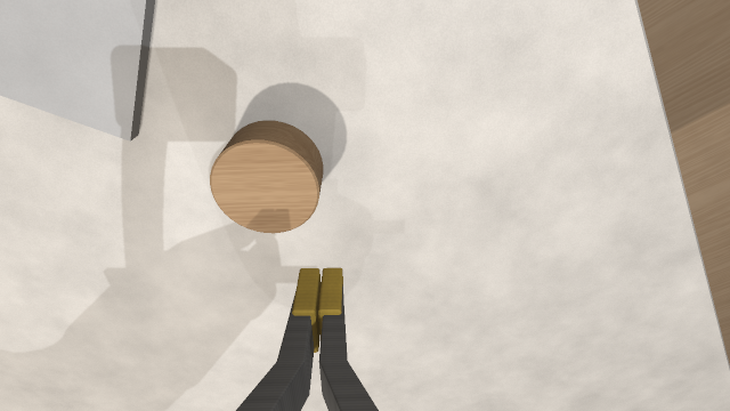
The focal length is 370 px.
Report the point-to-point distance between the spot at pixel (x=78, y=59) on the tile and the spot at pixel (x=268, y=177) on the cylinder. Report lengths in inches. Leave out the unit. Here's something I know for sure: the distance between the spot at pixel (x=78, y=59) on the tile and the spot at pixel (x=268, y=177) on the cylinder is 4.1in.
4.1

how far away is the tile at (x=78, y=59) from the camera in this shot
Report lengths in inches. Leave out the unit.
6.9

